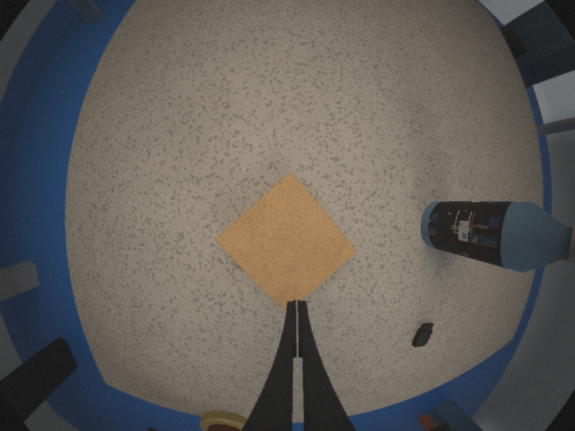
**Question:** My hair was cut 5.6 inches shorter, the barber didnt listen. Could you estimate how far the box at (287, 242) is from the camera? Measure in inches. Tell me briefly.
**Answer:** About 7.2 inches from the camera.

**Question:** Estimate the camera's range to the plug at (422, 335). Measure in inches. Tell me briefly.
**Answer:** 8.9 inches, roughly.

